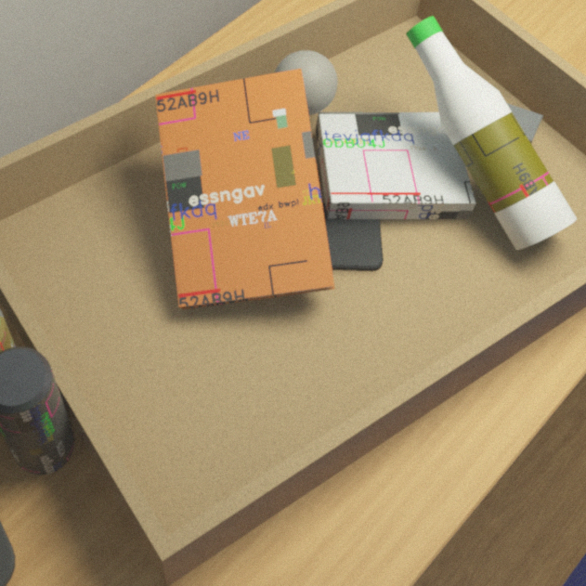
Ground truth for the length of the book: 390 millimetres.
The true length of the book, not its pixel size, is 390 millimetres.
